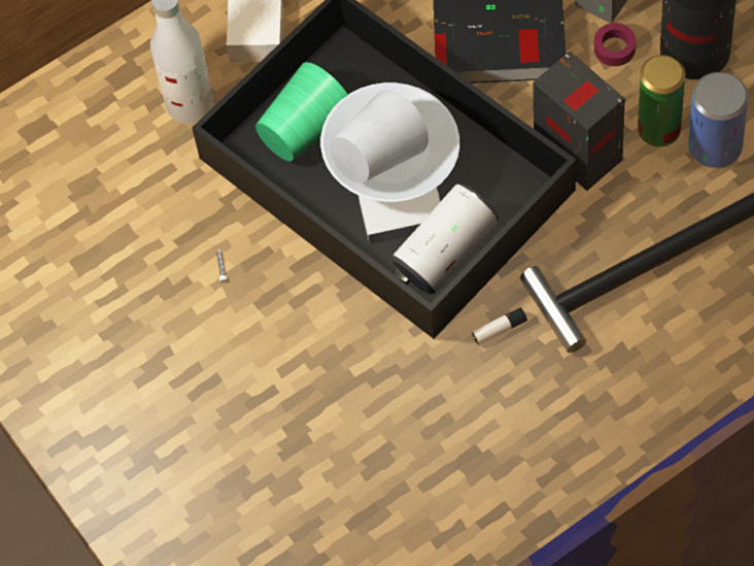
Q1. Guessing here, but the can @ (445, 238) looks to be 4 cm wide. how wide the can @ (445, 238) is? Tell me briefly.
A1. The span of the can @ (445, 238) from edge to edge is 6 cm.

